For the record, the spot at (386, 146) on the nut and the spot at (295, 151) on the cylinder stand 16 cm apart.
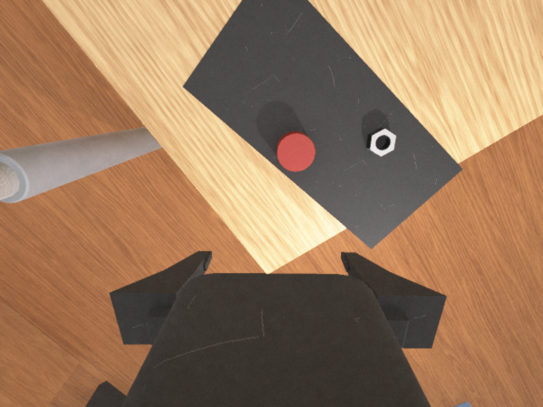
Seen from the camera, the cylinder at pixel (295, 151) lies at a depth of 43.9 cm.
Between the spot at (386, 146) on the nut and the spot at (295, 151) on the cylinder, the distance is 16 cm.
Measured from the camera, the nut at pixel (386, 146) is 45.6 cm away.
